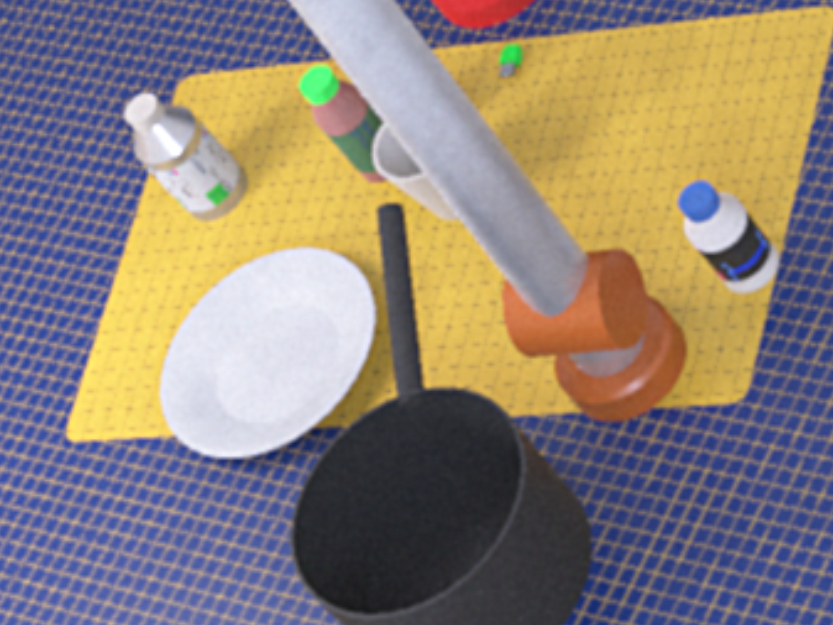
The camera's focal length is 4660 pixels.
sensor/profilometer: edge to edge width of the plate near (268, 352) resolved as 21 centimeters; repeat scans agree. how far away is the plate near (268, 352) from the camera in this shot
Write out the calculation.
True size ≈ 21.0 cm (your figure)
Edge pixels: (182, 437), (351, 268)
Size in the image = √((351 - 182)² + (437 - 268)²) = 239 px
Depth = focal length · true size / size in the image = 4660 · 21.0 / 239 = 409.5 cm
